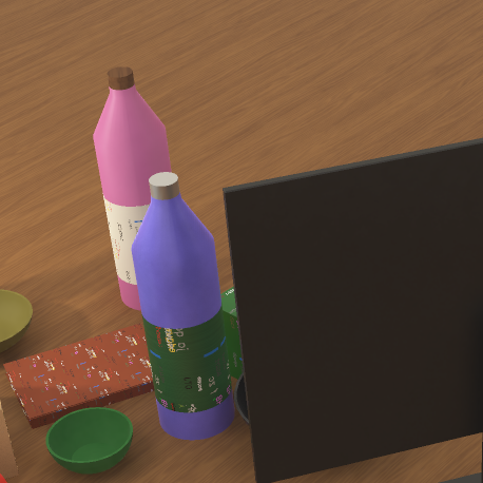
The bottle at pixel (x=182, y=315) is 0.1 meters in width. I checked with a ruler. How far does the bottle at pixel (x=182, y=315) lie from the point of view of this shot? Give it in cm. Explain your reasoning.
Physical span ≈ 10.0 cm, as given
Edges: (141, 310), (220, 300)
Span in the image = √((220 - 141)² + (310 - 300)²) = 80 px
Focal length ≈ 1350 px
Distance from the camera = focal length × physical span / span in the image = 1350 × 10.0 / 80 = 168.8 cm
